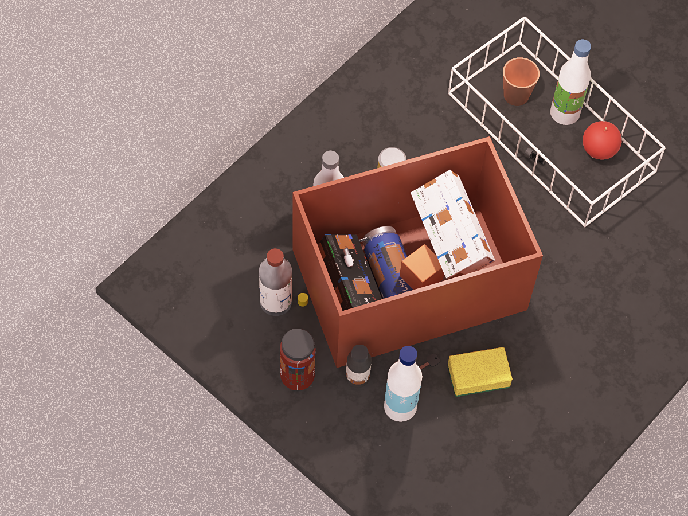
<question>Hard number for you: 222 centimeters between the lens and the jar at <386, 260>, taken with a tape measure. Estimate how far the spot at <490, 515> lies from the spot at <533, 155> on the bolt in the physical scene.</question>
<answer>around 54 centimeters</answer>
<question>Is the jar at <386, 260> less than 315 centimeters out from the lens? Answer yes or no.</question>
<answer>yes</answer>
